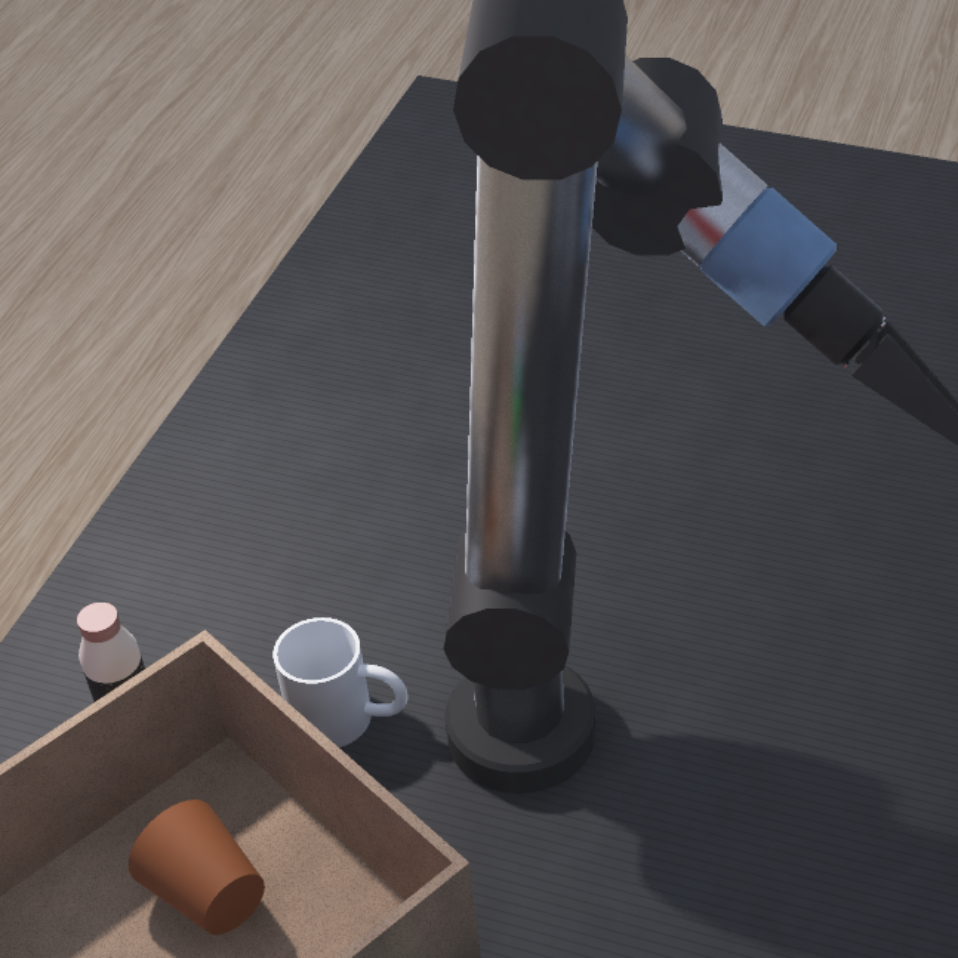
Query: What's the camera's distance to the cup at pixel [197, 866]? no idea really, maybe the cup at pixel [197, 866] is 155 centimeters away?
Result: roughly 126 centimeters
